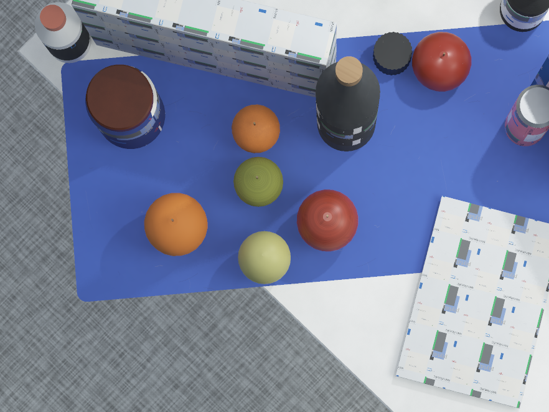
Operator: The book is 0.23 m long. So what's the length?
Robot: 0.23 m
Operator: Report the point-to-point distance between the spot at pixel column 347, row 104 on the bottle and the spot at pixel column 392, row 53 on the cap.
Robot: 0.22 m
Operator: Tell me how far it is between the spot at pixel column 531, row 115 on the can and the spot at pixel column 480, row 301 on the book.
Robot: 0.25 m
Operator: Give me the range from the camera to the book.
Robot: 1.9 m
